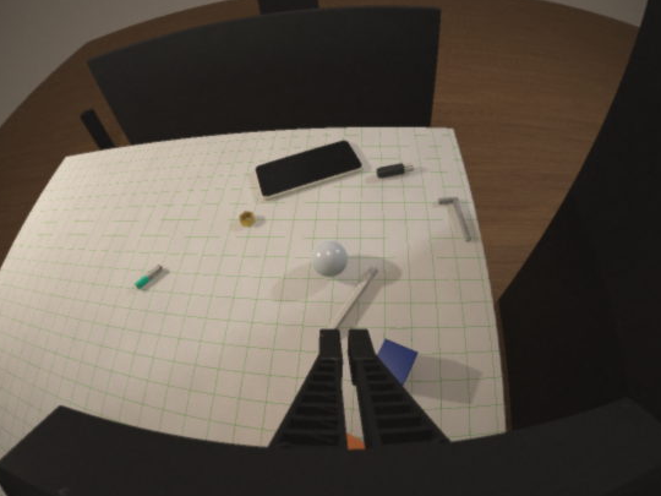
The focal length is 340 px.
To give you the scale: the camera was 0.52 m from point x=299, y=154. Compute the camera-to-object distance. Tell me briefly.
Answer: You said it's 0.52 m.
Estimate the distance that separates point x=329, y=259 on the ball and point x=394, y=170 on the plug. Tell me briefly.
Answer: Straight line: 0.184 m.
